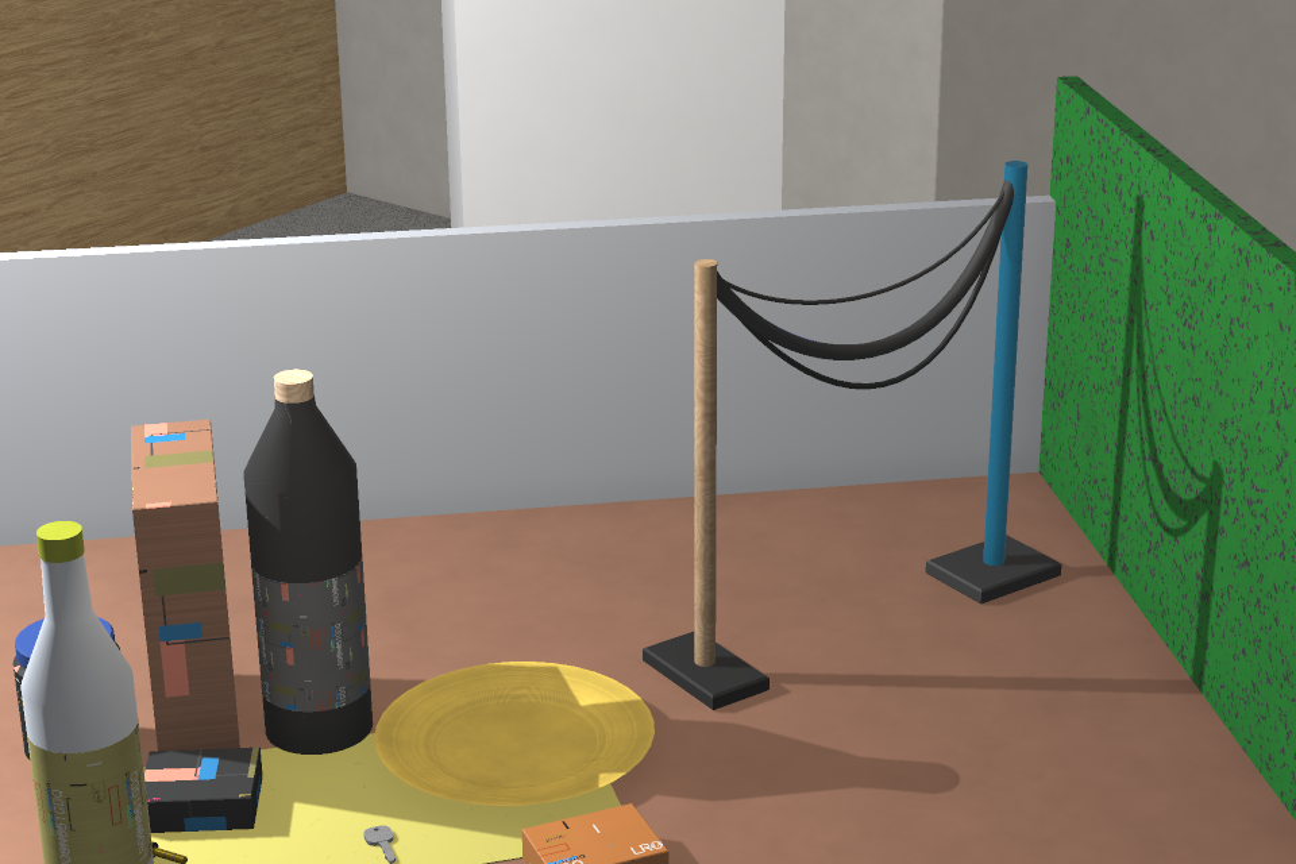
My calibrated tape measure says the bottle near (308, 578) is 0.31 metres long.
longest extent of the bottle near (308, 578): 0.31 metres
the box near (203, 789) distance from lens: 1.74 metres
